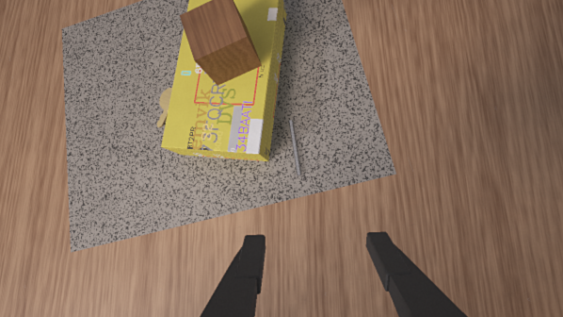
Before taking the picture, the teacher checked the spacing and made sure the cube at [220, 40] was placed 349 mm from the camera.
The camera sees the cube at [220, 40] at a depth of 349 mm.
